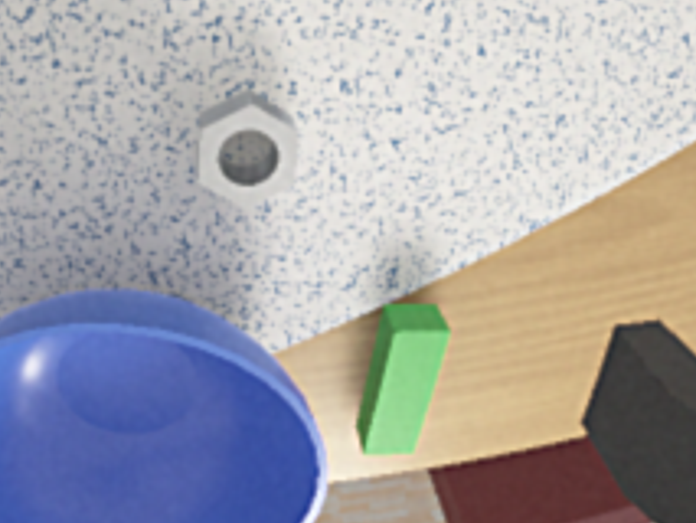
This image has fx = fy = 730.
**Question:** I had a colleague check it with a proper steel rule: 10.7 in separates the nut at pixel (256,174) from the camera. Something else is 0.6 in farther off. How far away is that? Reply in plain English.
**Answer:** That would be 11.3 in.

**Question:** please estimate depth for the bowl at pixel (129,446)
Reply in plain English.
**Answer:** Relative to the camera, the bowl at pixel (129,446) sits at a depth of 13.3 in.

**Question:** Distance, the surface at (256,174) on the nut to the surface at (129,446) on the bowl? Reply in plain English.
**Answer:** The surface at (256,174) on the nut and the surface at (129,446) on the bowl are 6.2 in apart.

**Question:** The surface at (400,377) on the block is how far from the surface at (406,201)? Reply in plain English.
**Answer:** In the real scene, the surface at (400,377) on the block and the surface at (406,201) are separated by 3.1 in, point to point.

